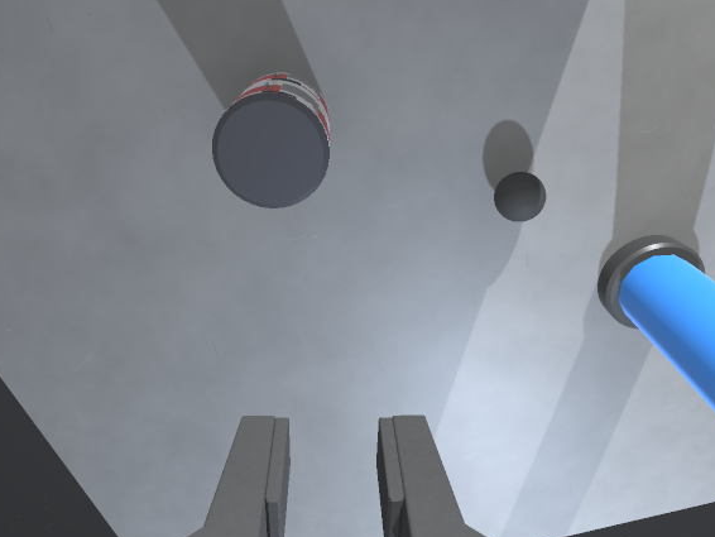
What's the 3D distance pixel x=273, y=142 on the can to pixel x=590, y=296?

approximately 349 mm

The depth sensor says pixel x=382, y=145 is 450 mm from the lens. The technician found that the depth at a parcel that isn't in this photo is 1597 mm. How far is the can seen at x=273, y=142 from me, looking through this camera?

approximately 335 mm

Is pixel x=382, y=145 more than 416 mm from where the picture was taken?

yes

